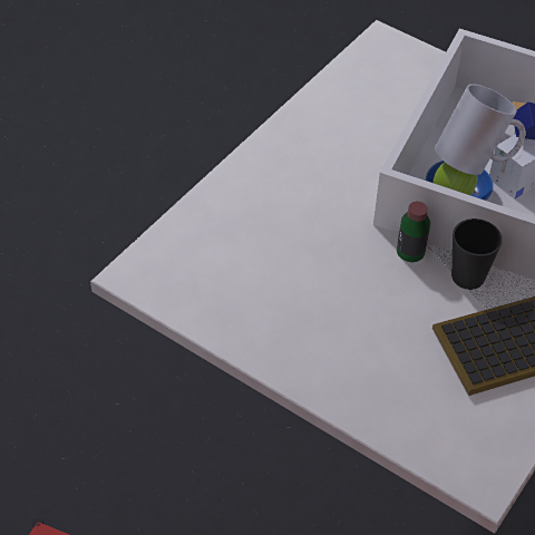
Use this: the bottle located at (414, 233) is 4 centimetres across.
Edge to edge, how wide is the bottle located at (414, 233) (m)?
0.04 m
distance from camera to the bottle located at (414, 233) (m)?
1.58 m
